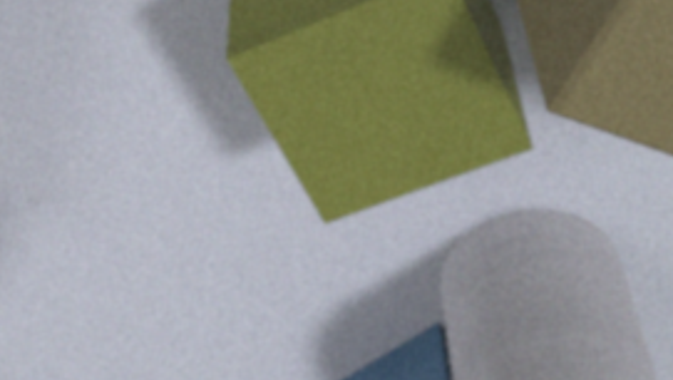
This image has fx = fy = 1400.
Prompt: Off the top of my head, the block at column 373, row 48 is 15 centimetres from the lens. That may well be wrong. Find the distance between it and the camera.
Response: 16.6 centimetres.

